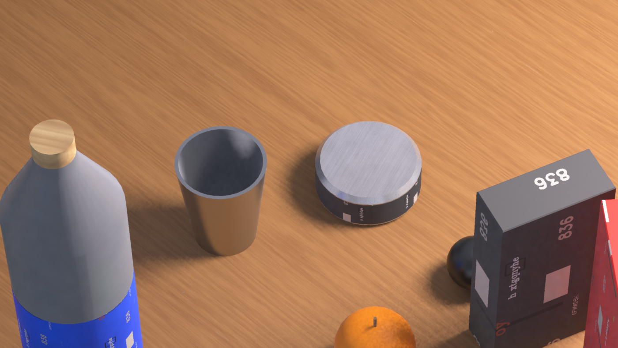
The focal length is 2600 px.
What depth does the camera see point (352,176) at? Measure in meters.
Approx. 2.06 meters

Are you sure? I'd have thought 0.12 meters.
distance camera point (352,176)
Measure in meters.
Approx. 2.06 meters

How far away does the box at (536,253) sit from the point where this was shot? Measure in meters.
Approx. 1.89 meters

